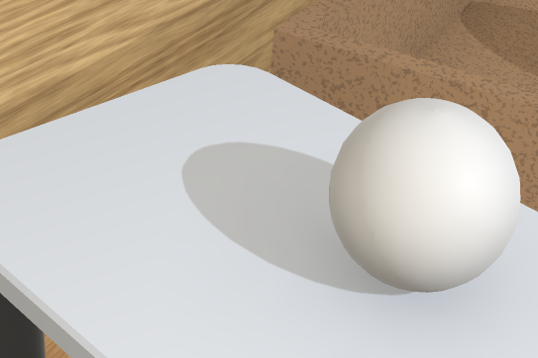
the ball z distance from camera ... 6.6 inches
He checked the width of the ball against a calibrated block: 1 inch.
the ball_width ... 1 inch
